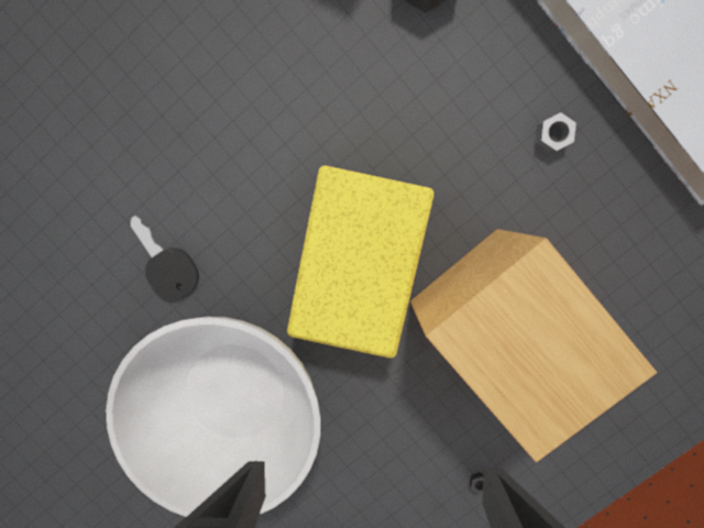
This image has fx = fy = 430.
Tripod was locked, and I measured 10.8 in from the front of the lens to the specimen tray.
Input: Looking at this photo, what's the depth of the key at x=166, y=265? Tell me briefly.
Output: Roughly 9.5 in from the viewpoint.
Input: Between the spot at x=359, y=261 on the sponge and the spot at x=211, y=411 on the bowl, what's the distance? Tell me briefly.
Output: ~5.1 in
